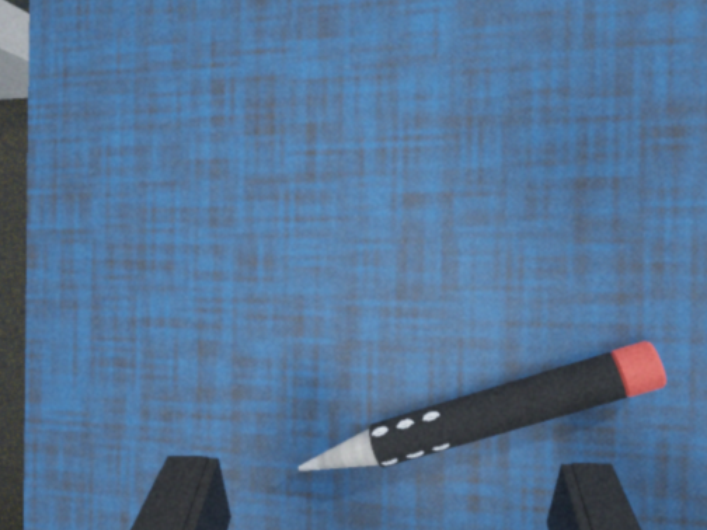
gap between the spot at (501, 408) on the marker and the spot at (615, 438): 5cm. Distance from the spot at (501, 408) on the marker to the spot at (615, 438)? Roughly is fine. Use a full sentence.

The vector from the spot at (501, 408) on the marker to the spot at (615, 438) has a length of 5cm.

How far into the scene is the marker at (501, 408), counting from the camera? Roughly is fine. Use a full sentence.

Seen from the camera, the marker at (501, 408) lies at a depth of 22cm.

